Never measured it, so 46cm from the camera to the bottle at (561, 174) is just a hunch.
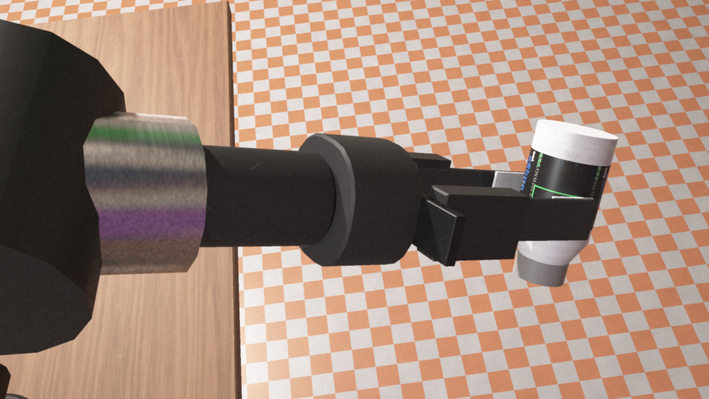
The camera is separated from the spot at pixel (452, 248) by 30cm.
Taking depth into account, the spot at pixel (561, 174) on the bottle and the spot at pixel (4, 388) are 53cm apart.
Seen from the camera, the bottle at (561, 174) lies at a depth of 38cm.
